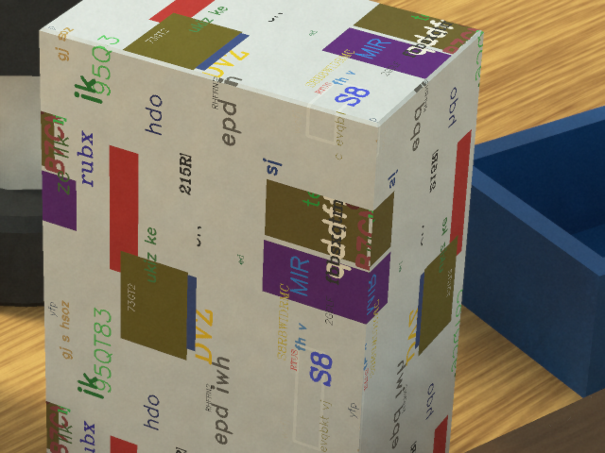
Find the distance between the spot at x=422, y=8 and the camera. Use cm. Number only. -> 103.8
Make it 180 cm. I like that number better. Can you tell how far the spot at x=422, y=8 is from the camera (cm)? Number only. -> 103.8
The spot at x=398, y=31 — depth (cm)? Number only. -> 67.5
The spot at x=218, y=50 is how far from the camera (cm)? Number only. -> 66.1
